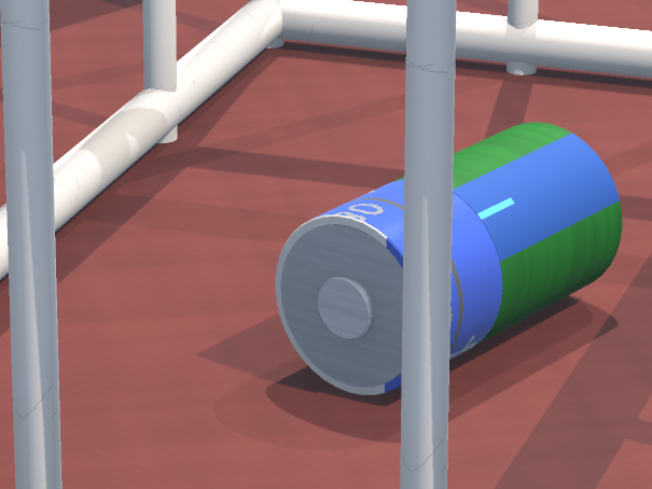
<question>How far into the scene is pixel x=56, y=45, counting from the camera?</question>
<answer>about 619 mm</answer>
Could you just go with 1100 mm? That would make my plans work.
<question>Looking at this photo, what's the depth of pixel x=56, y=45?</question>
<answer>about 619 mm</answer>
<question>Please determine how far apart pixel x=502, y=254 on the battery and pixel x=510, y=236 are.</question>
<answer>about 3 mm</answer>
